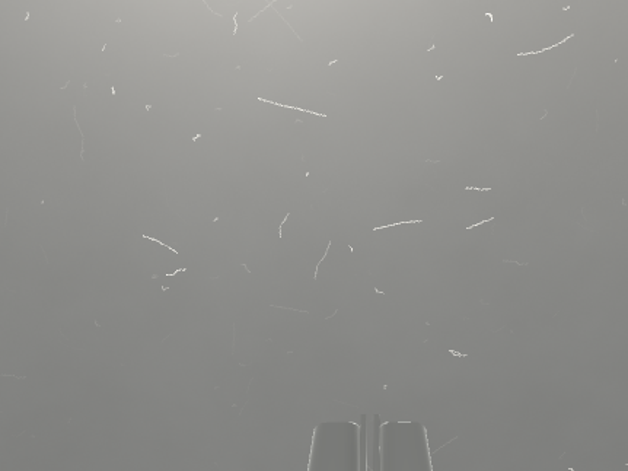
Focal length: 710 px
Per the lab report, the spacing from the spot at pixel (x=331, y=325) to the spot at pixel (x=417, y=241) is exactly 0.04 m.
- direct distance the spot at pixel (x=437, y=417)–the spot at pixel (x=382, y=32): 0.13 m
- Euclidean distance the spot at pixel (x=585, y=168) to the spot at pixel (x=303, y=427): 0.13 m
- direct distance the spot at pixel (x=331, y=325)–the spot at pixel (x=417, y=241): 0.04 m
